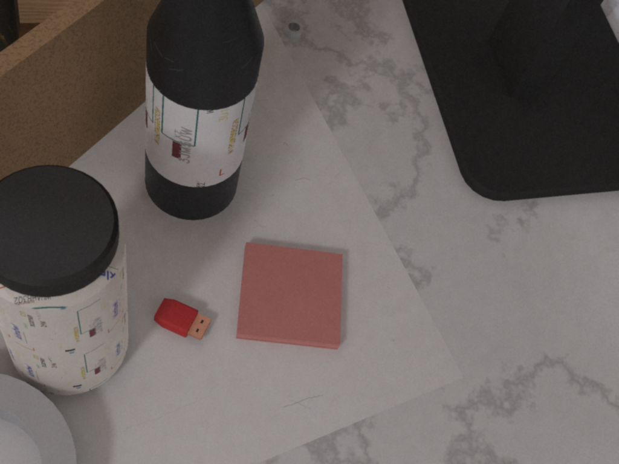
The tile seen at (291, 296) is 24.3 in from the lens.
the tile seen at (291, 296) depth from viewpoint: 24.3 in
